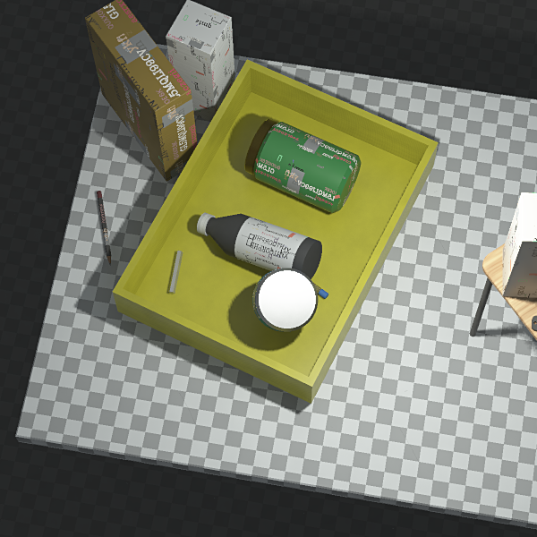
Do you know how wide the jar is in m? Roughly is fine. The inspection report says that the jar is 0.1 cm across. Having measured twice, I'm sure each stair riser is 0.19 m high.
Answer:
0.1 cm can't be right. It looks like about 0.1 m.
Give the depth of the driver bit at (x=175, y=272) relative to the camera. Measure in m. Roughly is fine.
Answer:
About 2.2 m from the camera.
